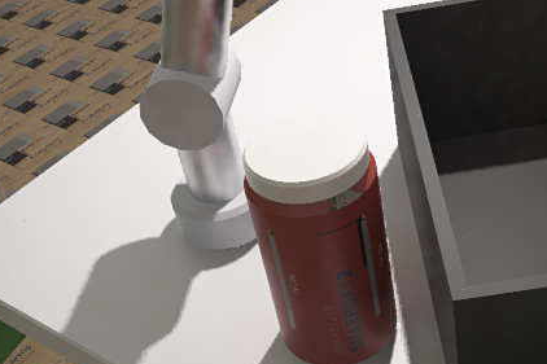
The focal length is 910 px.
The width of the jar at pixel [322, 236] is 7.3 cm.
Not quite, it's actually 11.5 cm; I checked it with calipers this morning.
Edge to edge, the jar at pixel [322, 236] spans 11.5 cm.
